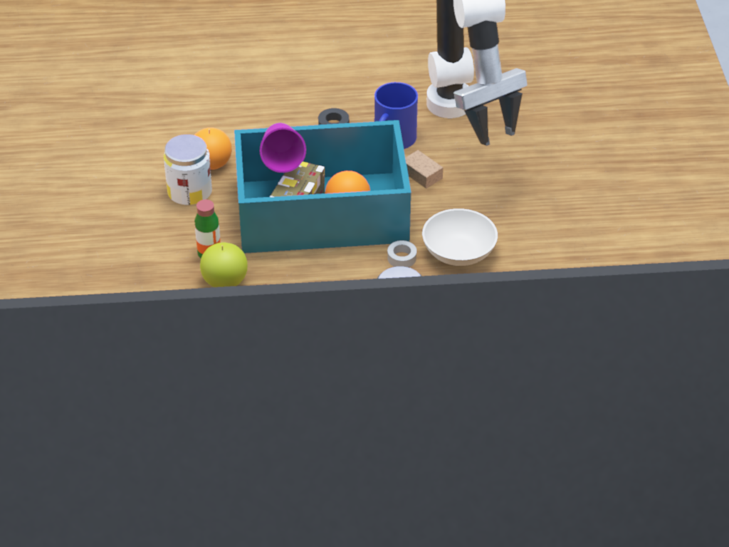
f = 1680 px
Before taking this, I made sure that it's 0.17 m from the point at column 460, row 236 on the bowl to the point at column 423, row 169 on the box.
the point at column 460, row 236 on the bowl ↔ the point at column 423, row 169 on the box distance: 0.17 m.
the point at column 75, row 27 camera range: 3.49 m.
